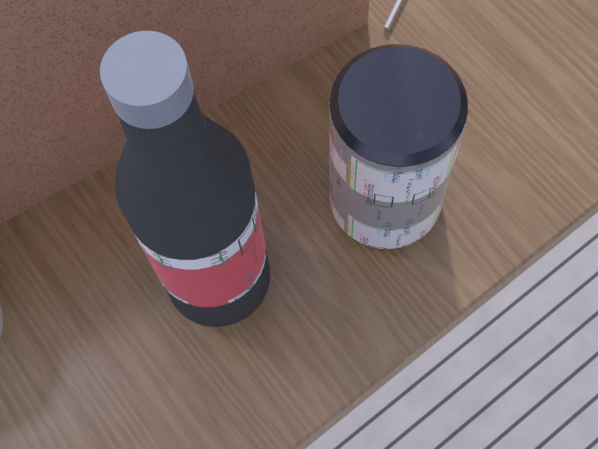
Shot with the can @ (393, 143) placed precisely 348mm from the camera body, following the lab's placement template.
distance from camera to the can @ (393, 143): 348mm.
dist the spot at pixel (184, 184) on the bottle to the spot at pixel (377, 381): 160mm.
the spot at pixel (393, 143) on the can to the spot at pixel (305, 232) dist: 106mm.
